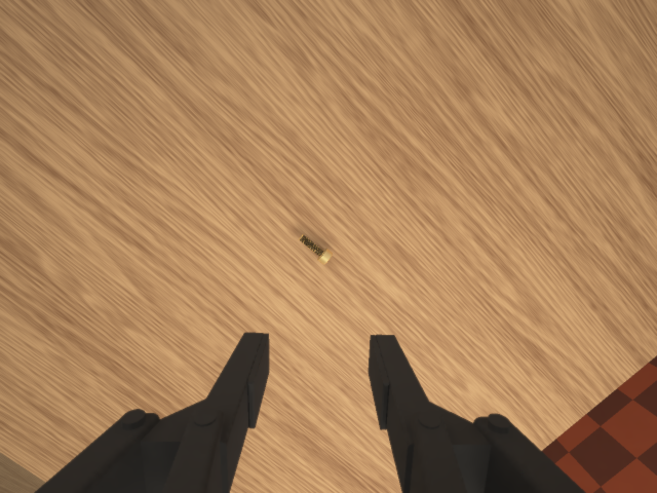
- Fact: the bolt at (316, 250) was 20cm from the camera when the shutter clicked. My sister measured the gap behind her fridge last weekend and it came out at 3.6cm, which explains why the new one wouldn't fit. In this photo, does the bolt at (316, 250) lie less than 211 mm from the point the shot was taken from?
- Yes
